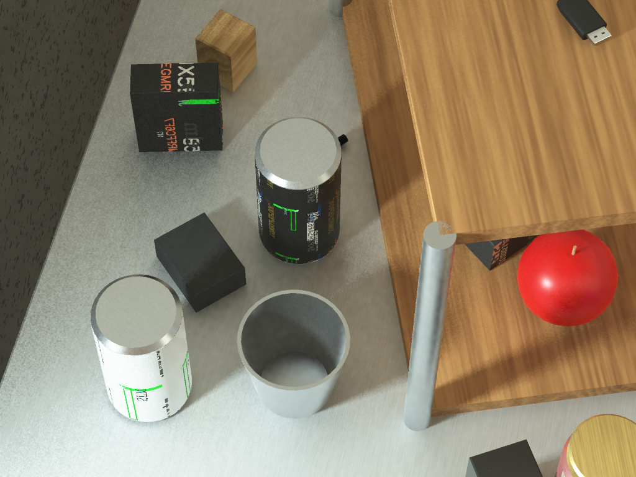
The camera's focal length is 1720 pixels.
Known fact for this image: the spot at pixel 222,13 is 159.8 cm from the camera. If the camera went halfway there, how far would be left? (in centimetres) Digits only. 79.9
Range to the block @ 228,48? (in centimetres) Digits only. 157.8
